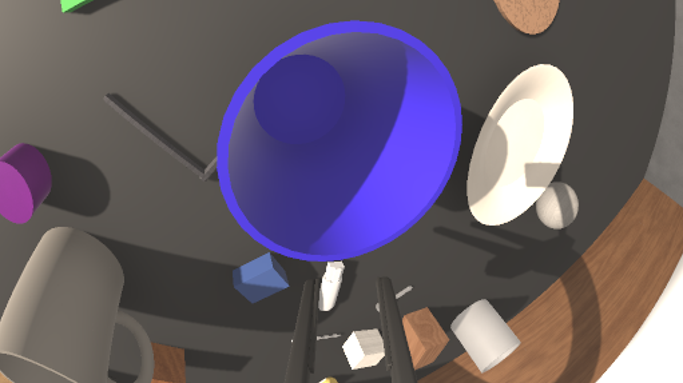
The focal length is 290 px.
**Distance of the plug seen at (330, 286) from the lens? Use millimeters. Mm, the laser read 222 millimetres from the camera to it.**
222 millimetres.

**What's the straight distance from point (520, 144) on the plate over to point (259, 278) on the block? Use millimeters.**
251 millimetres.

